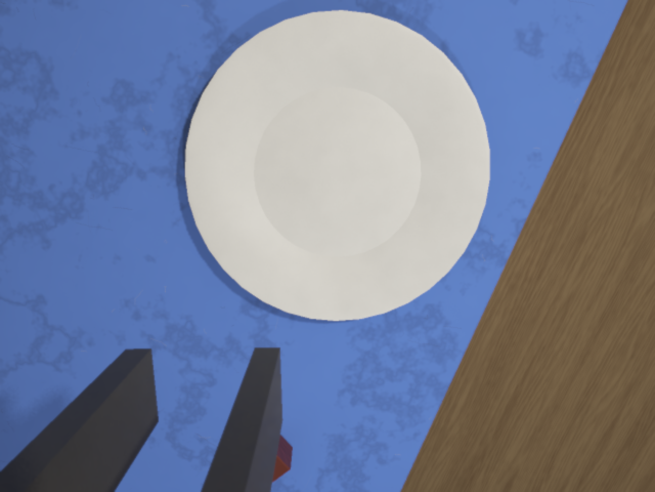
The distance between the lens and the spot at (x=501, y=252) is 13.7 inches.
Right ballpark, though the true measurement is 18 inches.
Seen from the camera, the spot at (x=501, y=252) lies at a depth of 18 inches.
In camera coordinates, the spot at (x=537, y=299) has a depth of 69.7 inches.
